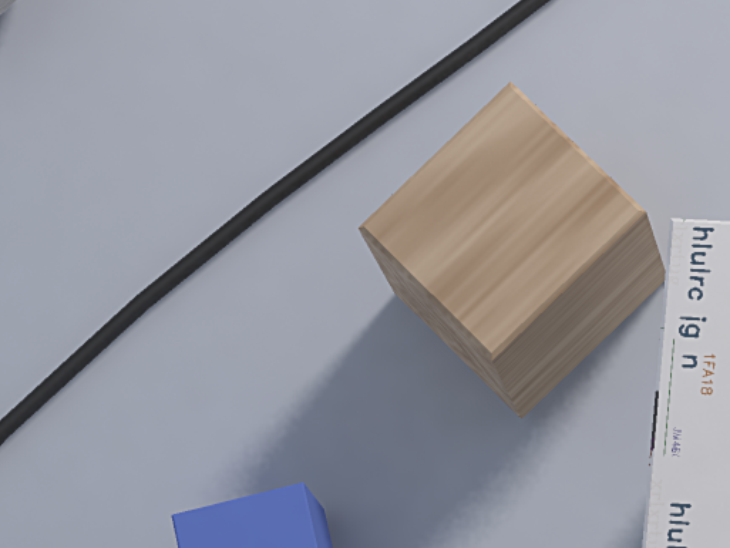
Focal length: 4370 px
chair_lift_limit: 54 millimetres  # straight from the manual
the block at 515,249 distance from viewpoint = 976 millimetres
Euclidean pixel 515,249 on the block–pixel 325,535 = 88 millimetres
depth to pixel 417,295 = 994 millimetres
